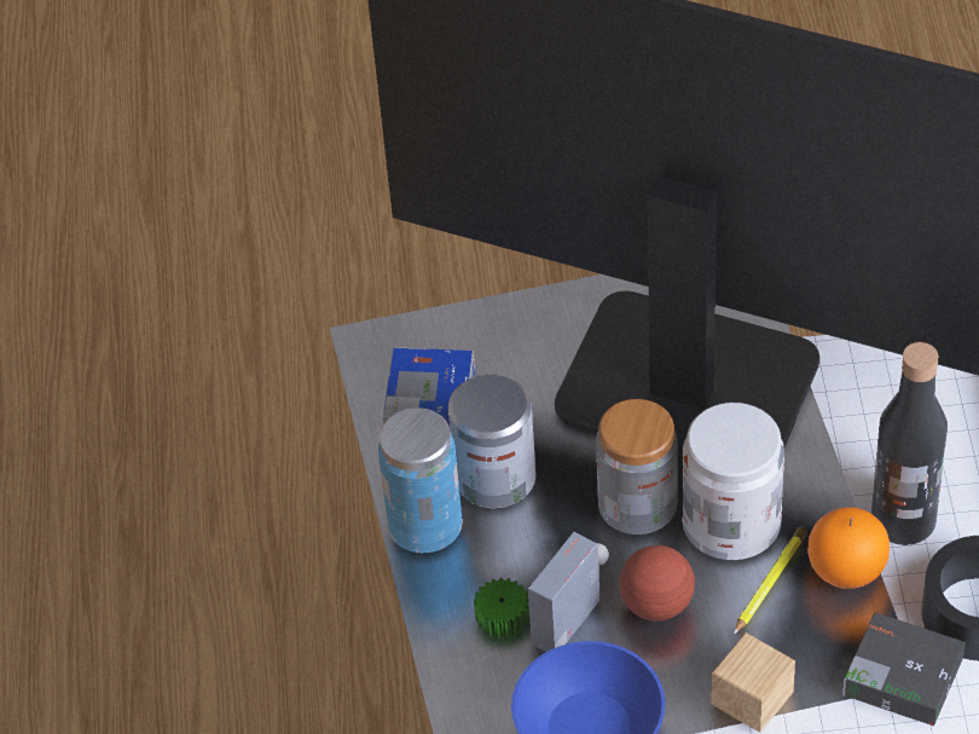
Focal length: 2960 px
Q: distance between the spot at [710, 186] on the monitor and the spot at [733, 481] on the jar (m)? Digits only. 0.26
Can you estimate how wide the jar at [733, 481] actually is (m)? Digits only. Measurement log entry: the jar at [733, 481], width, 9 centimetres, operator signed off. 0.09
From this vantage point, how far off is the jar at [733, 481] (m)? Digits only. 2.66
